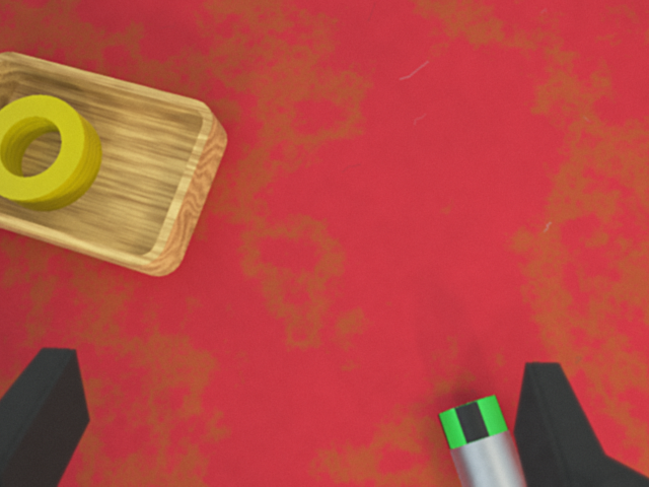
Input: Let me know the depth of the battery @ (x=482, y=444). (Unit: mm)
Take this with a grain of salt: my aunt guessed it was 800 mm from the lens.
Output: 282 mm.
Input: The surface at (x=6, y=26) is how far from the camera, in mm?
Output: 404 mm.
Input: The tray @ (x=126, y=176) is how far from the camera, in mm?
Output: 365 mm.
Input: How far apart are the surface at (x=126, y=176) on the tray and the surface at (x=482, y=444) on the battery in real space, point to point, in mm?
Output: 215 mm.
